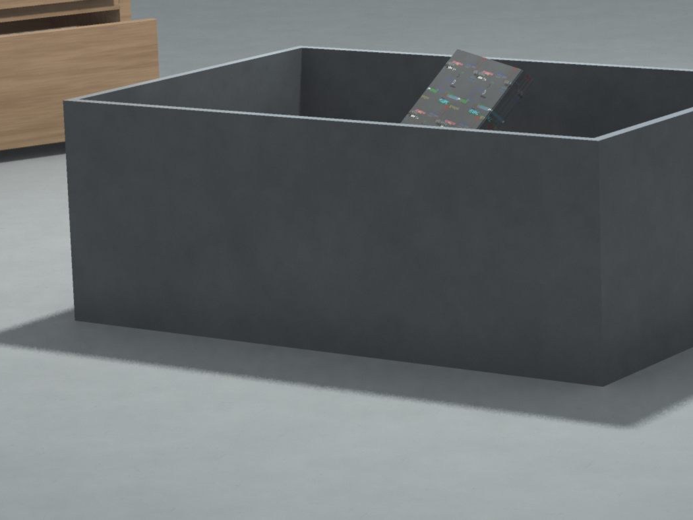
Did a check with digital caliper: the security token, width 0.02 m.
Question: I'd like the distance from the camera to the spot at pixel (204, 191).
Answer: approximately 2.98 m

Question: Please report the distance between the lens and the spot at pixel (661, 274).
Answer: approximately 2.84 m

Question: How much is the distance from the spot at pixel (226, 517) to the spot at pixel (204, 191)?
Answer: approximately 0.63 m

